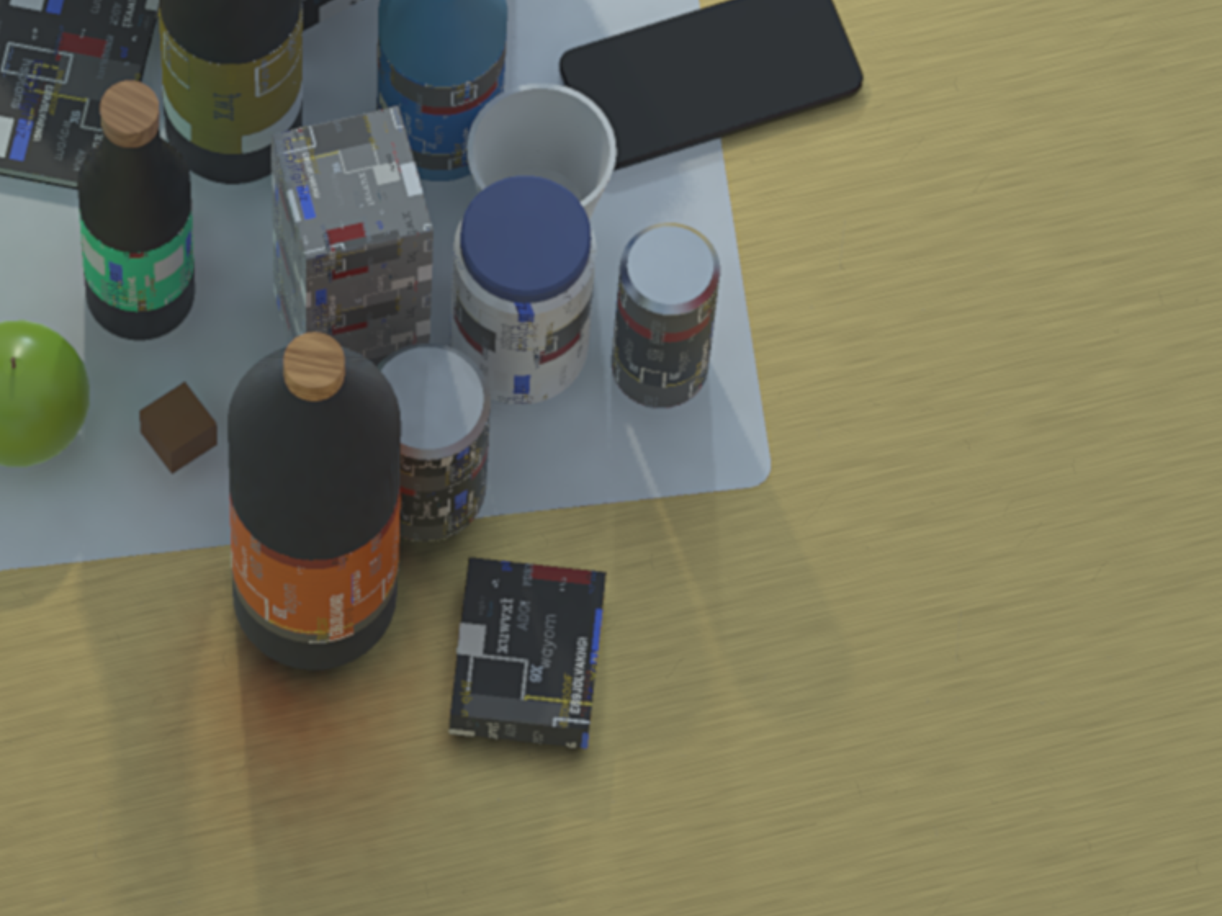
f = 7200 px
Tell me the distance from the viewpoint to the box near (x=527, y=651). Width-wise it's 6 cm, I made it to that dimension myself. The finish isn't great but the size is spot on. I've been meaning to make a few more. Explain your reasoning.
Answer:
Actual span ≈ 6.0 cm (from the question)
Edges: (459, 644), (595, 659)
Span in the image = √((595 − 459)² + (659 − 644)²) = 137 px
Distance = focal length × actual span / span in the image = 7200 × 6.0 / 137 = 315.3 cm
